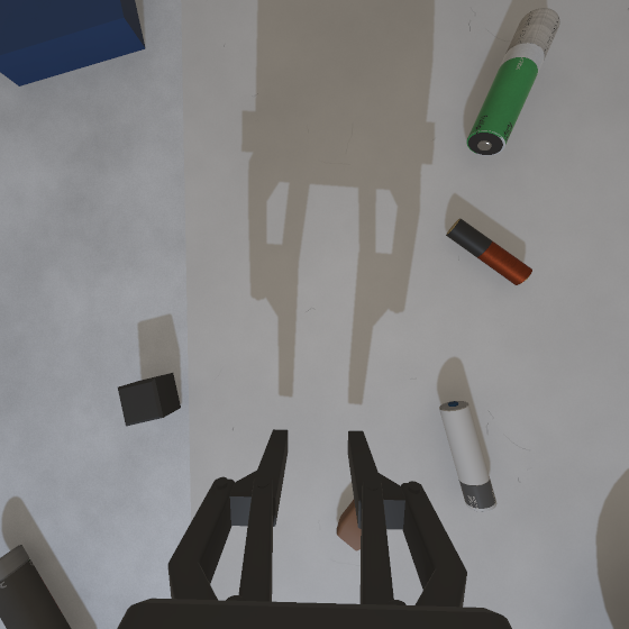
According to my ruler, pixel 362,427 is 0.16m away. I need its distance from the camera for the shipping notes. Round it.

0.16m

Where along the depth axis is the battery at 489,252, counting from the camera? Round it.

about 0.15m

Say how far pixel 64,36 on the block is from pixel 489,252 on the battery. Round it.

about 0.24m

